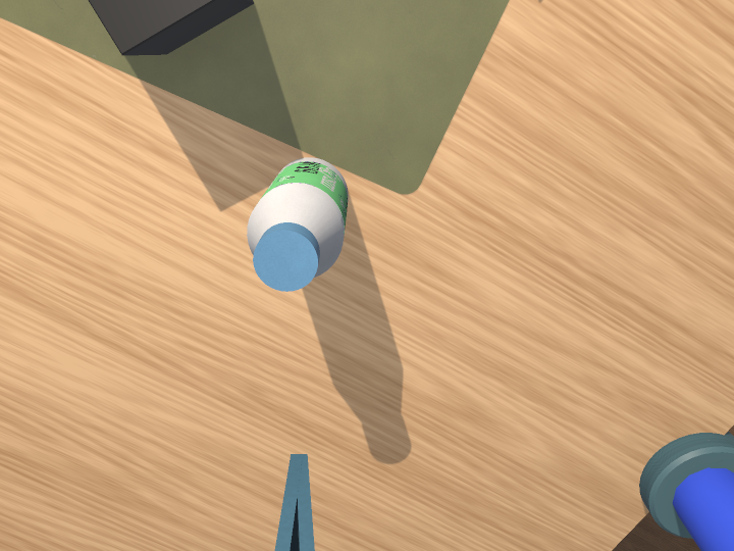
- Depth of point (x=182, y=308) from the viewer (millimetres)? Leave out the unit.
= 426
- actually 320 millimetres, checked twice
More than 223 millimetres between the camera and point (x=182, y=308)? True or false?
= true
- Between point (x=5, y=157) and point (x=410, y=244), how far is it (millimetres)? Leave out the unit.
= 205
